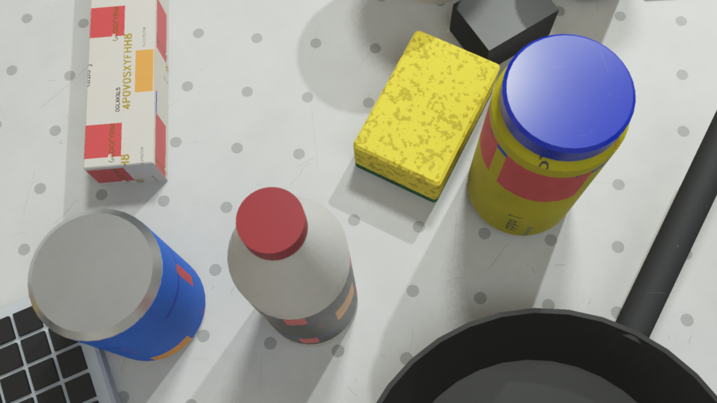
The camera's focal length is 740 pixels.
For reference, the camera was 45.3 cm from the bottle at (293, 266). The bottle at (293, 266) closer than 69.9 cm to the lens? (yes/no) yes
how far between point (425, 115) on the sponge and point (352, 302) around 18.6 cm
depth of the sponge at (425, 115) around 66.8 cm
